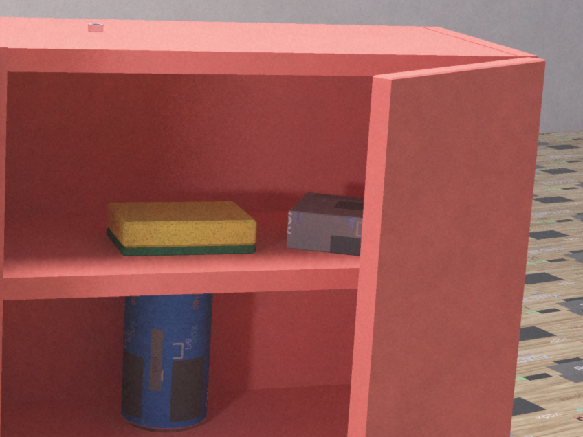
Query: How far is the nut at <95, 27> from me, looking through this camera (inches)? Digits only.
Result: 42
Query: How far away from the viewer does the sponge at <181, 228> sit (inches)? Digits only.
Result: 42.1
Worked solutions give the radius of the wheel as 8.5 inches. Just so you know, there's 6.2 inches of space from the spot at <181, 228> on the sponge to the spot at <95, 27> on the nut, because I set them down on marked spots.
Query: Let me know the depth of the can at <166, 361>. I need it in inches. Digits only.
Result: 46.2
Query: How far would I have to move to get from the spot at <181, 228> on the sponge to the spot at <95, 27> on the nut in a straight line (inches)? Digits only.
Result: 6.2
